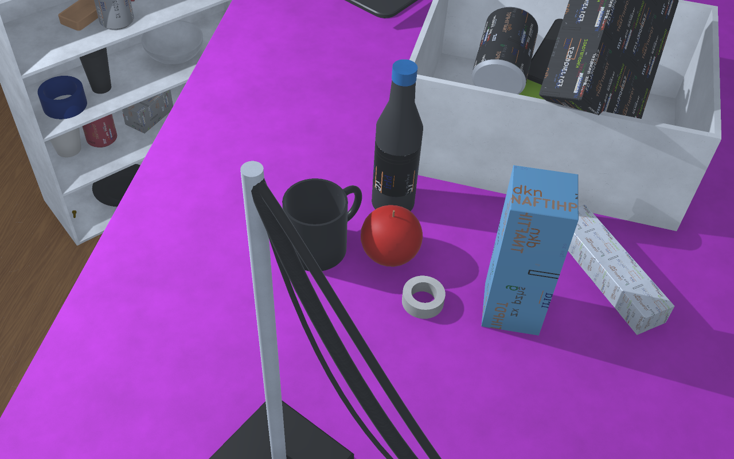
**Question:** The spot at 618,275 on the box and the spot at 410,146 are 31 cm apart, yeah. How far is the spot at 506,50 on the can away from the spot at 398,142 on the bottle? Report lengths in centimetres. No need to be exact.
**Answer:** approximately 21 cm

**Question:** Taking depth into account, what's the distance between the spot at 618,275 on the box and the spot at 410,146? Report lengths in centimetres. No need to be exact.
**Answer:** 31 cm

